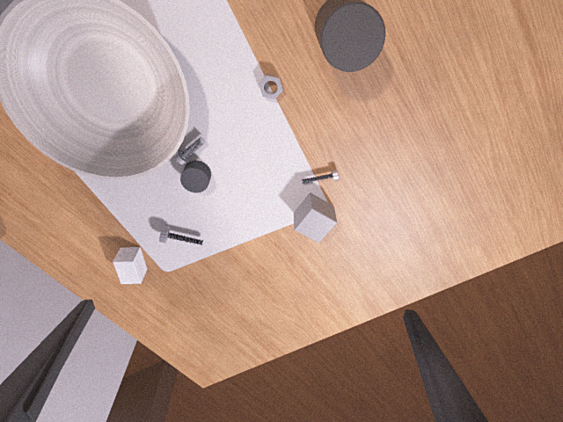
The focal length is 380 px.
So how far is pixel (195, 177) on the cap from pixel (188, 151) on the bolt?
0.026 metres
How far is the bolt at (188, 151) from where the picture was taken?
0.376 metres
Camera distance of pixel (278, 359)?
2.047 metres
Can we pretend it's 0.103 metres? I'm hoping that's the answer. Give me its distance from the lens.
2.047 metres
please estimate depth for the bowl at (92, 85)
0.348 metres
